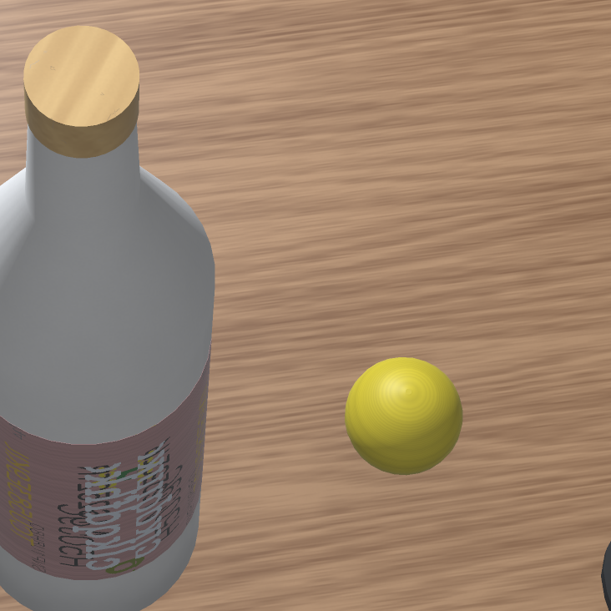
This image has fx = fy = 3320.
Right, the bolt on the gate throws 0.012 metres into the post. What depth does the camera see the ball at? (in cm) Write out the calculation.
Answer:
True size ≈ 3.9 cm
Edges: (345, 416), (462, 416)
Apparent size = 462 − 345 = 117 px
Depth = focal length × true size ÷ apparent size = 3320 × 3.9 ÷ 117 = 110.7 cm
